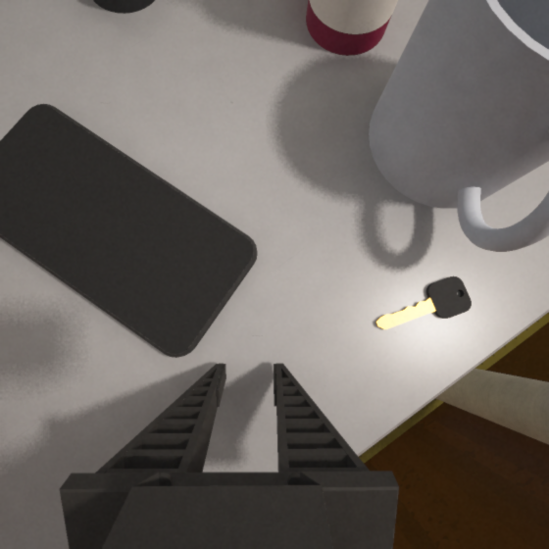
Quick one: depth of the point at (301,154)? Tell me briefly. Somewhere near 7.5 in.
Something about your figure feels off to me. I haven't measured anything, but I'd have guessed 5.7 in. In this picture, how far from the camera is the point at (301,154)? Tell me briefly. Approximately 7.5 in.
